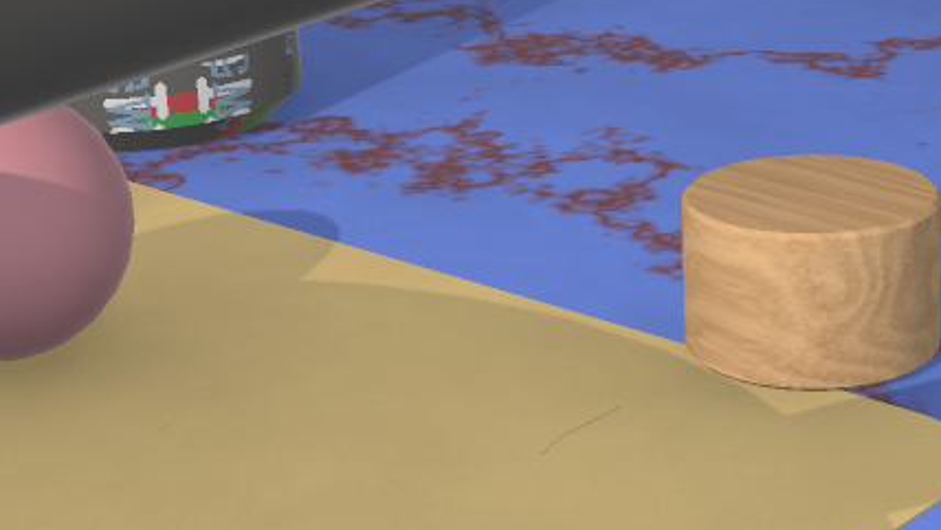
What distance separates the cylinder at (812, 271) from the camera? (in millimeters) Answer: Around 292 mm.
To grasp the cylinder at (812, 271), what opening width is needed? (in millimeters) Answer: About 37 mm across.
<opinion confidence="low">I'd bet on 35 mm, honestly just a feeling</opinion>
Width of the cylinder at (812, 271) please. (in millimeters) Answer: Something like 37 mm.
